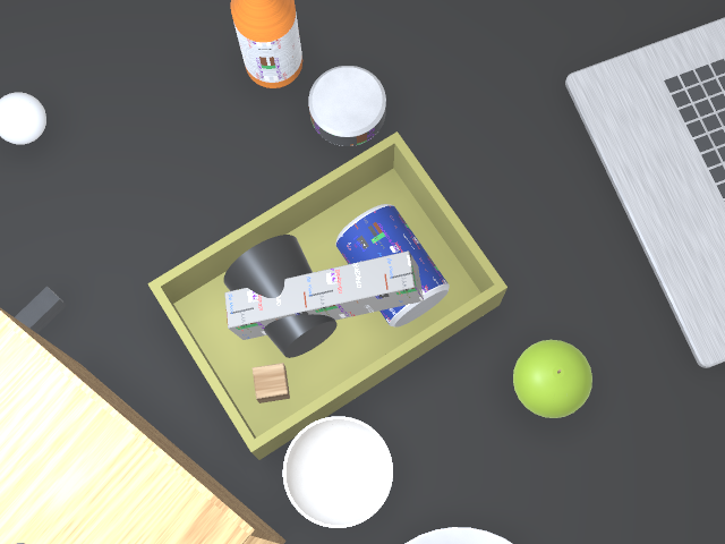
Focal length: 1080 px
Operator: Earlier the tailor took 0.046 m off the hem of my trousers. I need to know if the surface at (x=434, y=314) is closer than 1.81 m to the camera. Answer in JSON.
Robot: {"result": true}
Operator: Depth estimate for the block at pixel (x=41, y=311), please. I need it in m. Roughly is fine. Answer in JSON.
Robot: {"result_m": 1.13}
